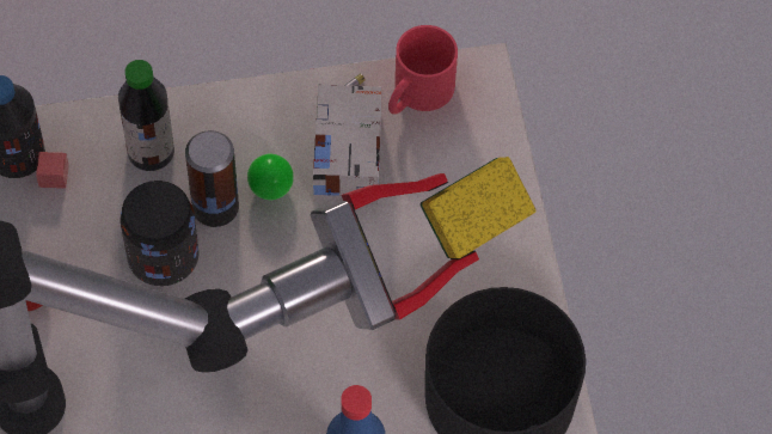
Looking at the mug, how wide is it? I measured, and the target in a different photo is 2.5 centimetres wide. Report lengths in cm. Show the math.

Distance ~ 251.0 cm
Edges: (396, 67), (456, 75)
Size in pixels = sqrt((456 - 396)**2 + (75 - 67)**2) = 61 px
Focal length ~ 2180 px
Actual size = distance * size in pixels / focal length = 251.0 * 61 / 2180 = 7.0 cm
